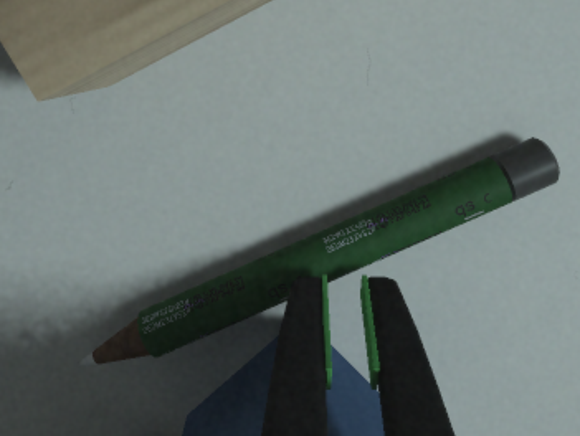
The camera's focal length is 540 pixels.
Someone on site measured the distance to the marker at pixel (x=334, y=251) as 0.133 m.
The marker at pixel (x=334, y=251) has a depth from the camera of 0.133 m.
